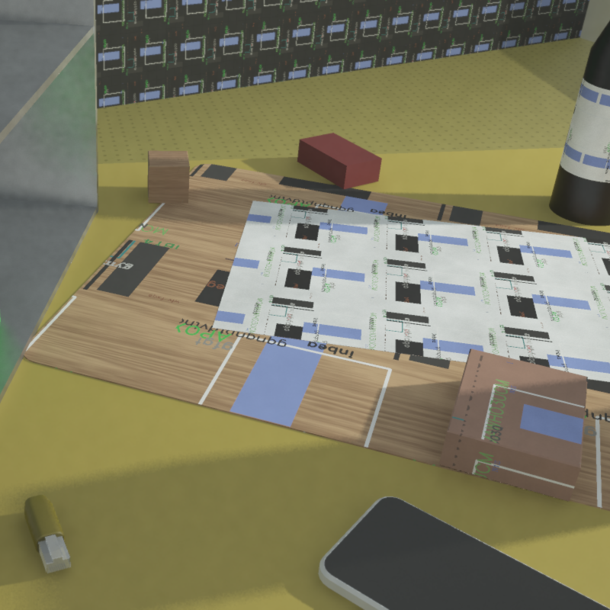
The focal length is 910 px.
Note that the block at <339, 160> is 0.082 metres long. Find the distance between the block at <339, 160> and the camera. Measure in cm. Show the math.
True span ≈ 8.2 cm, as given
Edges: (300, 140), (376, 181)
Span in the image = sqrt((376 - 300)^2 + (181 - 140)^2) = 86 px
Depth = focal length * true span / span in the image = 910 * 8.2 / 86 = 86.8 cm
